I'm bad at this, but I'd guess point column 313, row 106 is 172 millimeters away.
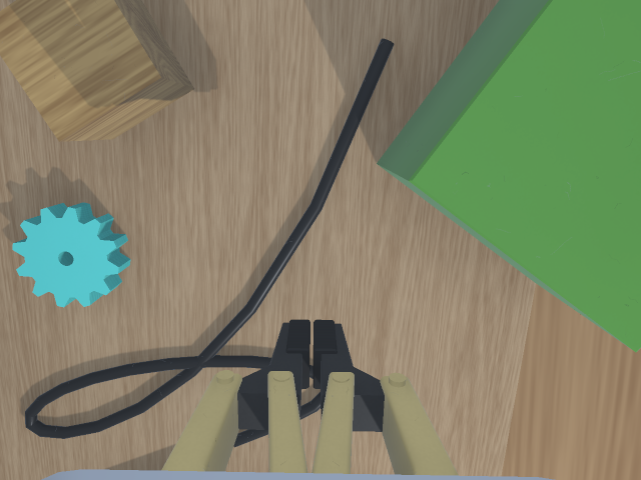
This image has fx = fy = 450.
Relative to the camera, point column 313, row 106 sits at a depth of 209 millimeters.
